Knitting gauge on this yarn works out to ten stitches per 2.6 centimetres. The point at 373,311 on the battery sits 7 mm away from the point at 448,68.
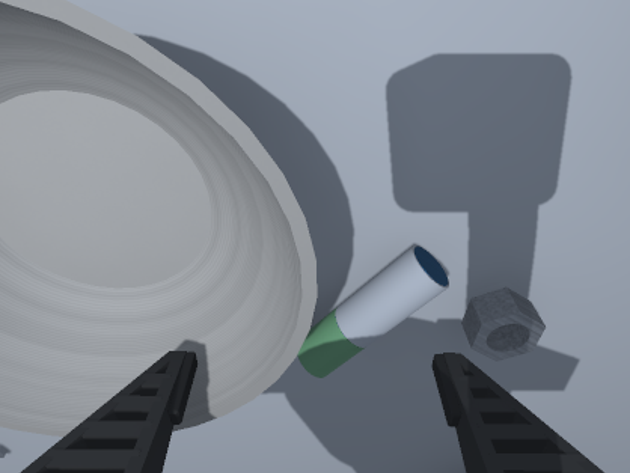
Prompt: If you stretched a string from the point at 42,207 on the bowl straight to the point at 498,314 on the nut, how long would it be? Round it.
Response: 13 centimetres

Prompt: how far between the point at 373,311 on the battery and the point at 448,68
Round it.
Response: That 7 mm doesn't fit this picture. I'd estimate 7 centimetres.

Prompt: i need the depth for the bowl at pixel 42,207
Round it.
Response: 11 centimetres

